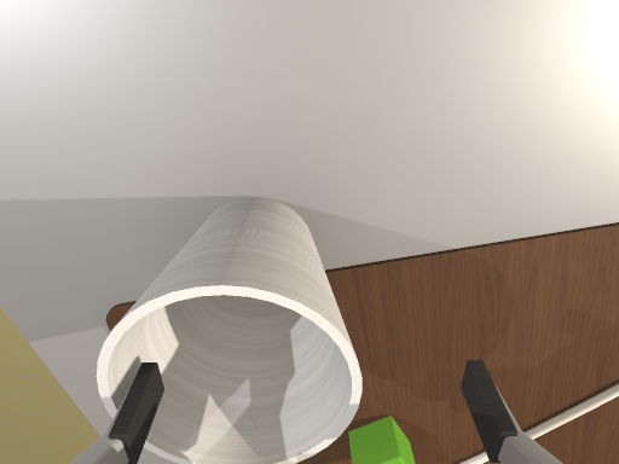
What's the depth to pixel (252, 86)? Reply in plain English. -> Relative to the camera, pixel (252, 86) sits at a depth of 165 mm.
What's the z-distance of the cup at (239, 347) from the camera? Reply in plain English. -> Measured from the camera, the cup at (239, 347) is 178 mm away.
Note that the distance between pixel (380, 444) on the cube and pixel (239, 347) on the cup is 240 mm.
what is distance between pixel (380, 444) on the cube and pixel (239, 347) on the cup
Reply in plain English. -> The distance from pixel (380, 444) on the cube to pixel (239, 347) on the cup is 240 mm.
